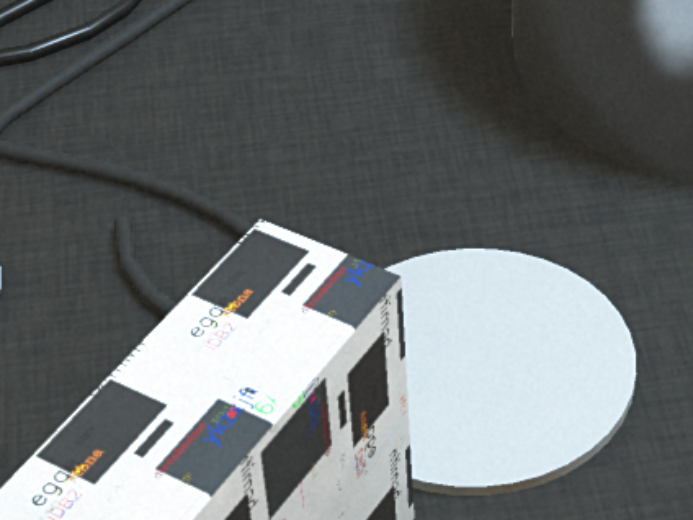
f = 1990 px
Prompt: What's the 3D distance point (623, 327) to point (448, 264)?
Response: 5.9 centimetres.

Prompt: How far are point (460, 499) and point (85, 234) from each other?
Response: 16.1 centimetres.

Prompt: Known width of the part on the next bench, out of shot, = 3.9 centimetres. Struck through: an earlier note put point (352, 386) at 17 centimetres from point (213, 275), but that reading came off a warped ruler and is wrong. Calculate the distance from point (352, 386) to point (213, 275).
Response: 4.3 centimetres.

